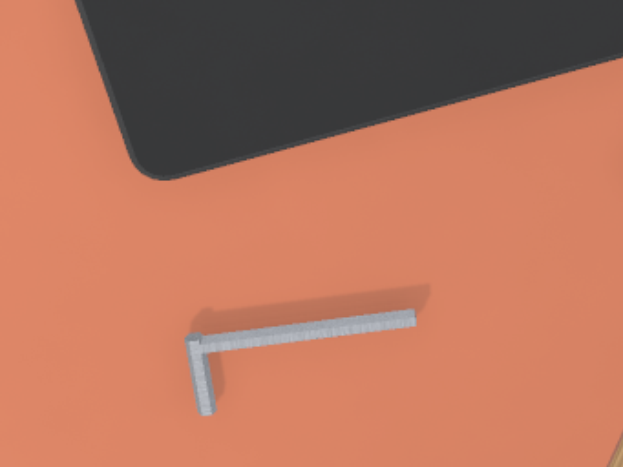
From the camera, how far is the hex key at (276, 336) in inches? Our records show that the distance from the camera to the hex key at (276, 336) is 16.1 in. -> 16.1 in
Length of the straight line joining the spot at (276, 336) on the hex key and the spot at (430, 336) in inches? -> 1.8 in
